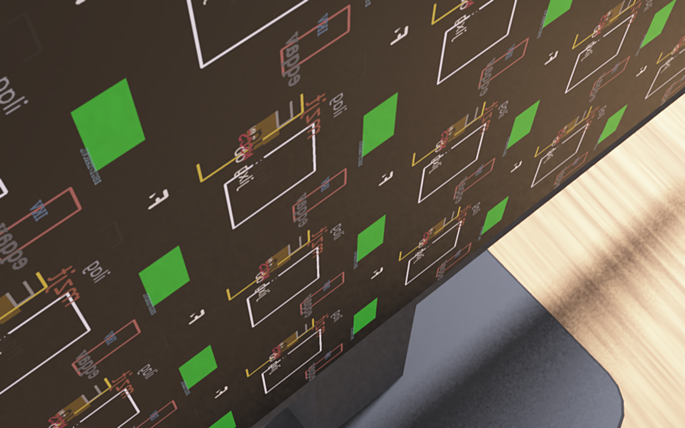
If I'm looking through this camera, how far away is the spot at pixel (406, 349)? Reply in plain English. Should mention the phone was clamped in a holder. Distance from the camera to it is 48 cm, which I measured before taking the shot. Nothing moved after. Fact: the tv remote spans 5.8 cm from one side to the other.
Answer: 48 cm, as you mentioned.
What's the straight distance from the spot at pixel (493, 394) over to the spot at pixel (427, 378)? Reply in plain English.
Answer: Straight line: 3.4 cm.
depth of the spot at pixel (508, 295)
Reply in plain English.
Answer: It's 53.8 cm away.
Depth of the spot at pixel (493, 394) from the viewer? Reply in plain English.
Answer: Depth: 51.3 cm.
